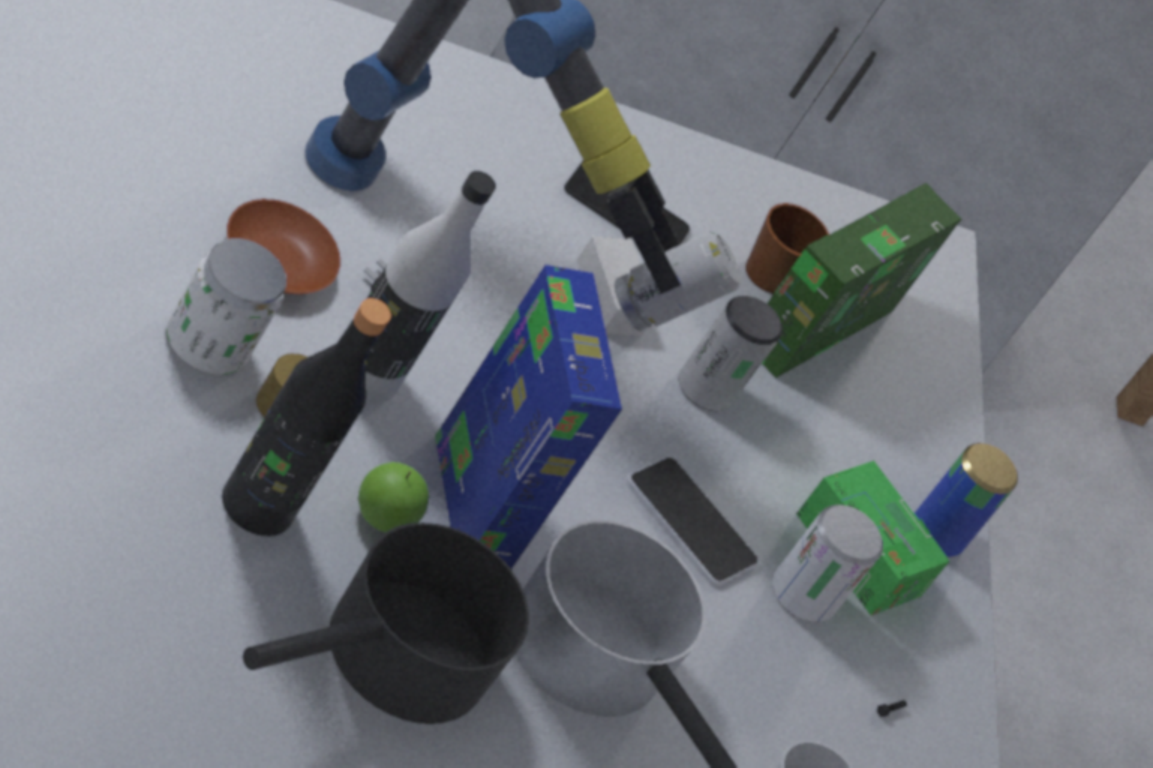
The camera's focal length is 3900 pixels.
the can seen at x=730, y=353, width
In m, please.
0.06 m
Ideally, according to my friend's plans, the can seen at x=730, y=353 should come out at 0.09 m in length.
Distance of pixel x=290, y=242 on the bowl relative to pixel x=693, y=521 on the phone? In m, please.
0.51 m
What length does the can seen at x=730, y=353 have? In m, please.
0.13 m
